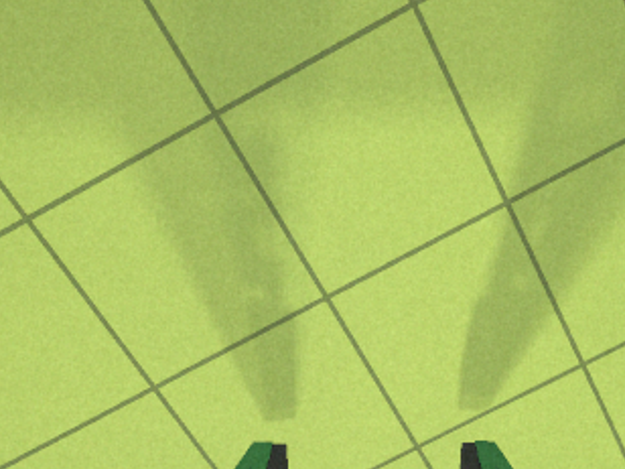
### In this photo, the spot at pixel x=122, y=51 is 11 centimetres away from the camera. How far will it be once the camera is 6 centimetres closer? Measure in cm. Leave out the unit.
5

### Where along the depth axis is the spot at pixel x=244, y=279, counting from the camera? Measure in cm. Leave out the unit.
11.9

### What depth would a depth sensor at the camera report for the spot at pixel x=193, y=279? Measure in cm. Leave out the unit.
11.9

